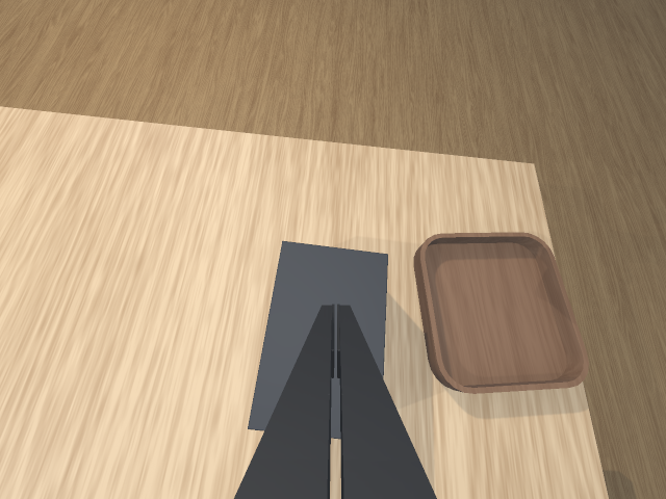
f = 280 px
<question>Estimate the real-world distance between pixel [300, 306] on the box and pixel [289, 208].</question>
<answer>174 mm</answer>
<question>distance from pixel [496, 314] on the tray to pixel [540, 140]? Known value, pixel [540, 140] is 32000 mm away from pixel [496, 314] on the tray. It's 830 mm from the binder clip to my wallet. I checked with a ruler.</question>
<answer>About 1759 mm, going by the photo. Is 32000 mm a typo?</answer>
